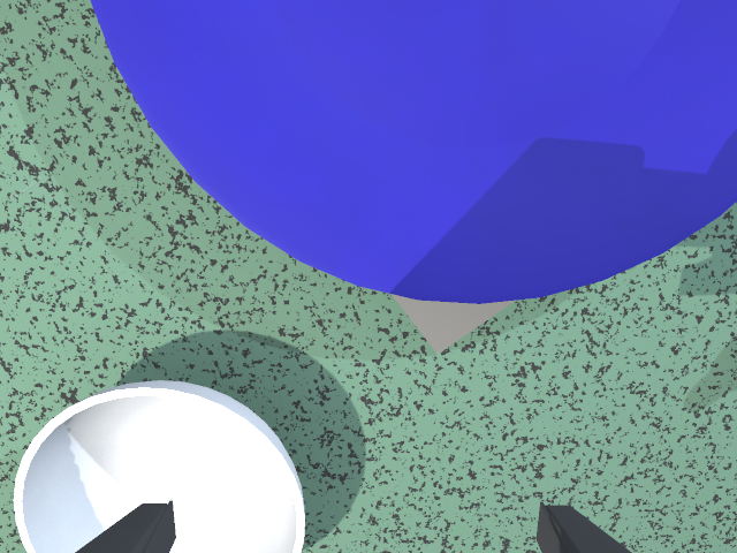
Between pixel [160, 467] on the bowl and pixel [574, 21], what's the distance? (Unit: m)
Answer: 0.227
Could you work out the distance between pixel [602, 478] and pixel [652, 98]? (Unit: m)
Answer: 0.152
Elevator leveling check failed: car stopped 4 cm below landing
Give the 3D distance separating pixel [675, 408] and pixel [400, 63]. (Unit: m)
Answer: 0.173
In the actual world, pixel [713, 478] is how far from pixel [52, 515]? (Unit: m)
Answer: 0.266
